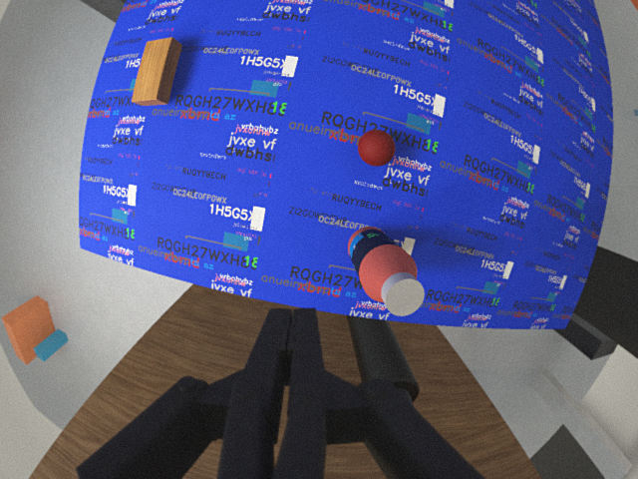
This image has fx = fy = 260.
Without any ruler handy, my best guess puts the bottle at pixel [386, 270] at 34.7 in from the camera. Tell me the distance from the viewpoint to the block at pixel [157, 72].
8.4 in
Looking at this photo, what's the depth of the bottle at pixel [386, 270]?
7.5 in
